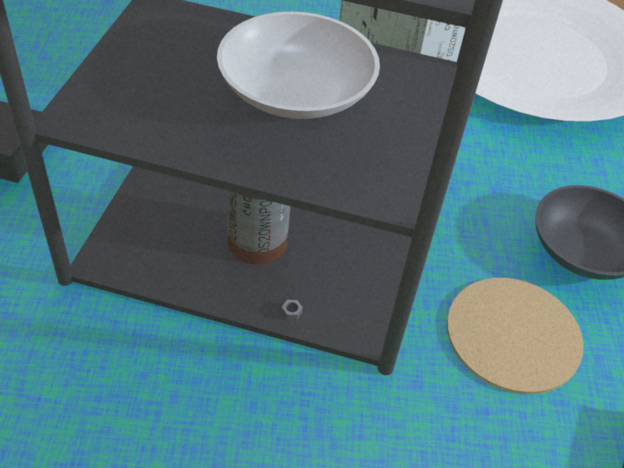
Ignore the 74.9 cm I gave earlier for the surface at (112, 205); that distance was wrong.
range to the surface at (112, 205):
61.3 cm
